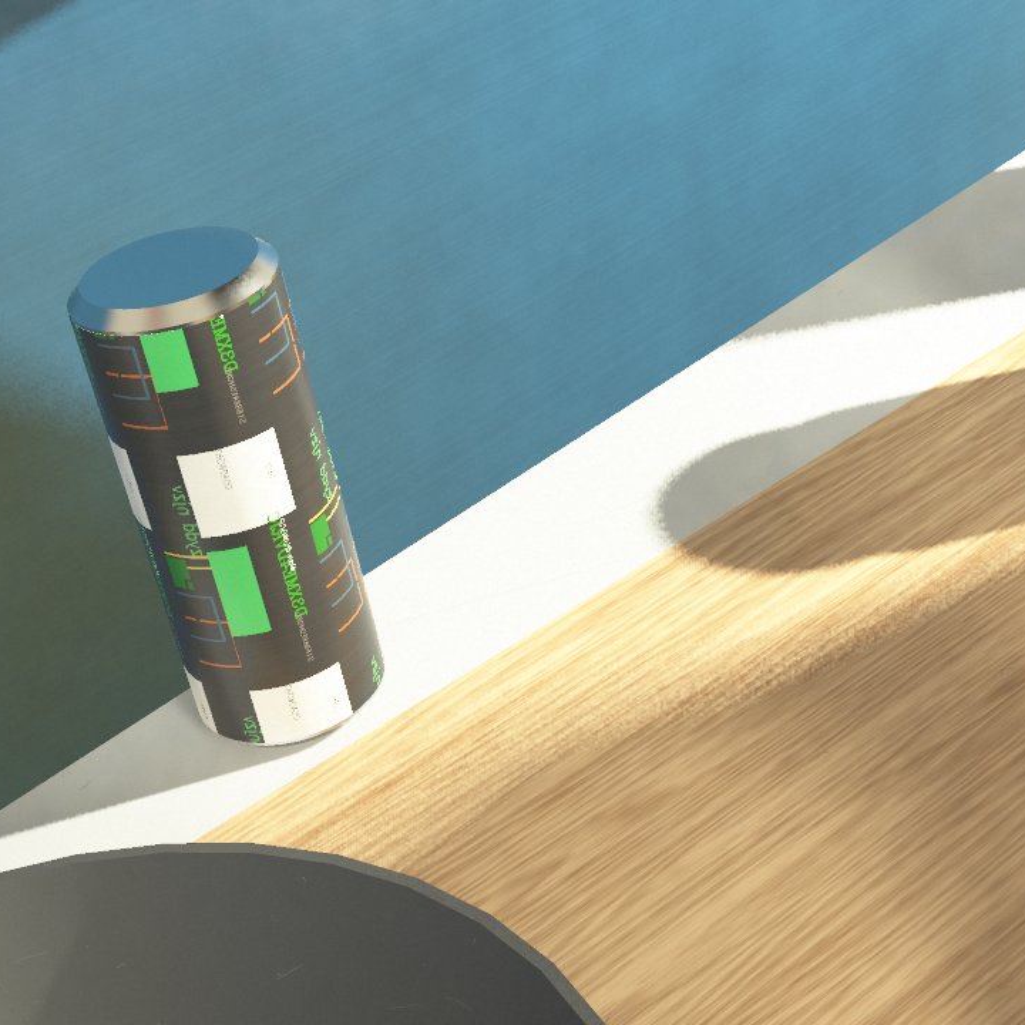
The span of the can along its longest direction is 13.9 cm.
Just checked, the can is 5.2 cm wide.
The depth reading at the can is 49.8 cm.
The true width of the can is 5.2 cm.
